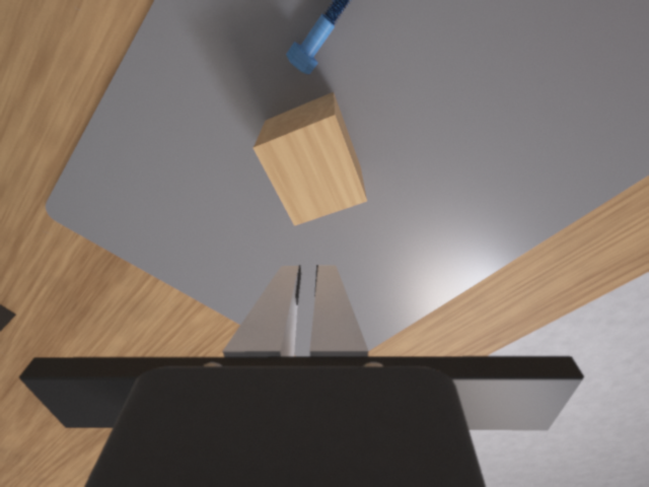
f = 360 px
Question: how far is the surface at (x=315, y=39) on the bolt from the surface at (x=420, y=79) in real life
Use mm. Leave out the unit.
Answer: 58

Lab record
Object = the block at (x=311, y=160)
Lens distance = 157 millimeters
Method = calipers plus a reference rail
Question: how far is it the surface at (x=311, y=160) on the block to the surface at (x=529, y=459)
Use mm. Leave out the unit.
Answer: 2699

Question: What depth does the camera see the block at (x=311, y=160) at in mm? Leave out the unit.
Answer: 157

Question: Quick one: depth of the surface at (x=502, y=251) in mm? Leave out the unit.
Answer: 233

